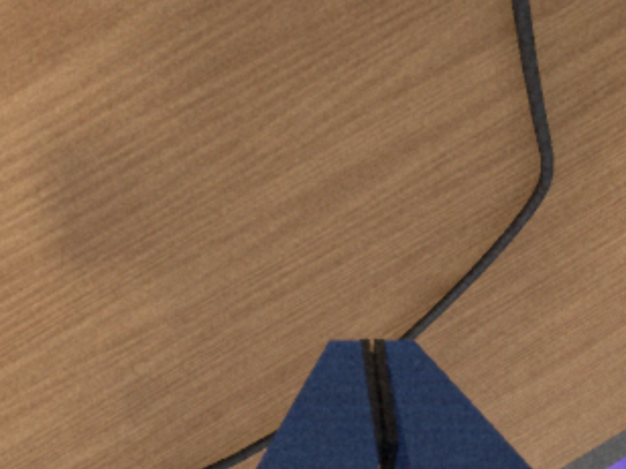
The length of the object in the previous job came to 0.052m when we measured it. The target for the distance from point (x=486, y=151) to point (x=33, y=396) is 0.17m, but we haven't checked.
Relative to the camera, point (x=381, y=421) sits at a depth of 0.12m.
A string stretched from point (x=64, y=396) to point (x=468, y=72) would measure 0.215m.
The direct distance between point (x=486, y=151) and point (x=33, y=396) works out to 0.217m.
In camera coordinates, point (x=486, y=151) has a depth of 0.261m.
